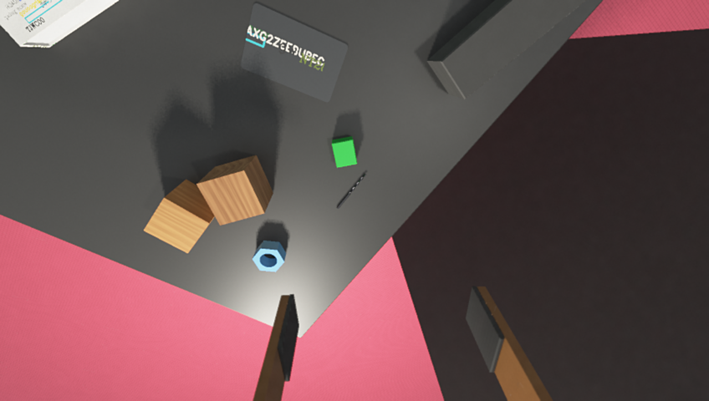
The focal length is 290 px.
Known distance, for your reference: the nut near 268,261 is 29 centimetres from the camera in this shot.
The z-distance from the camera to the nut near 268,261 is 29 centimetres.
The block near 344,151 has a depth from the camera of 23.8 centimetres.
